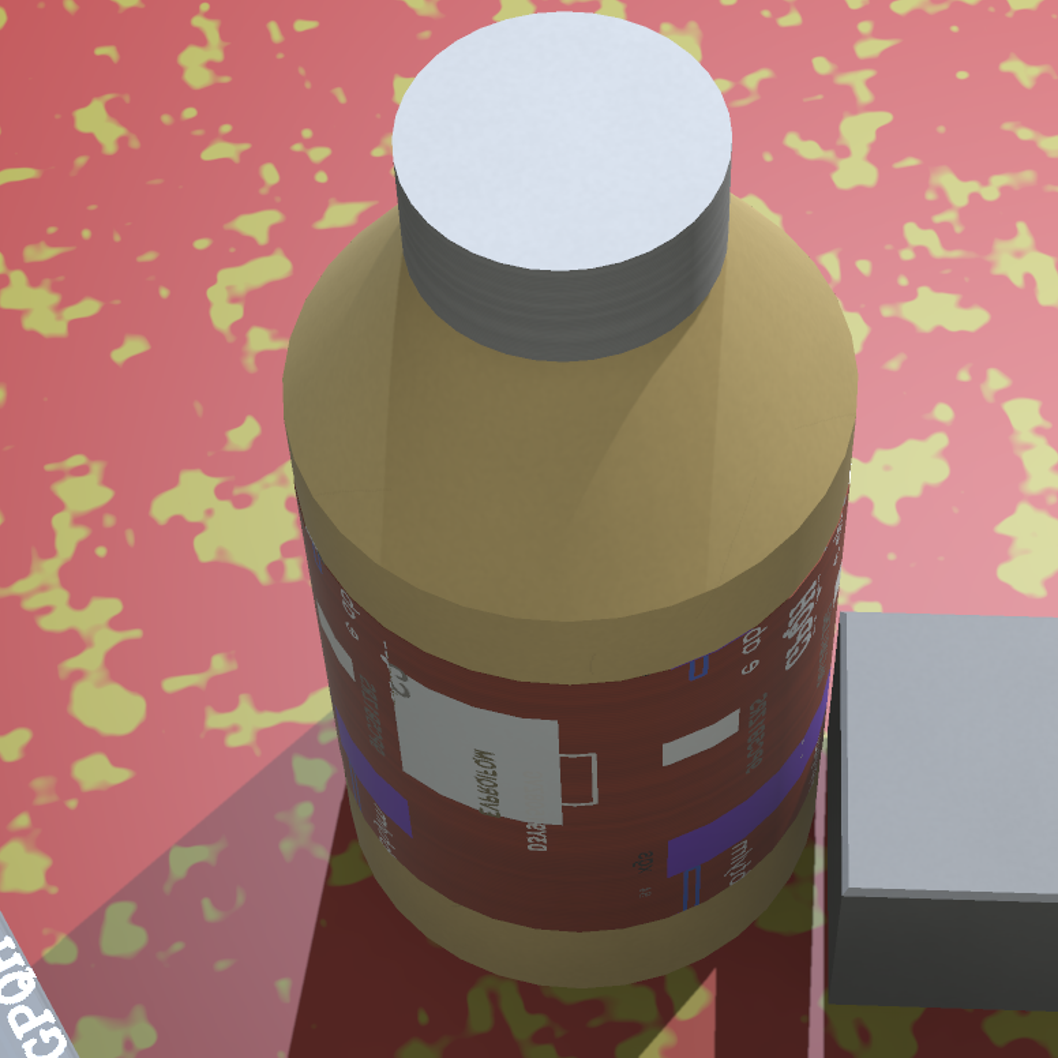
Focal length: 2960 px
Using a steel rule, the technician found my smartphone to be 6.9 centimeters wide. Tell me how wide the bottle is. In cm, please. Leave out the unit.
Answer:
5.5
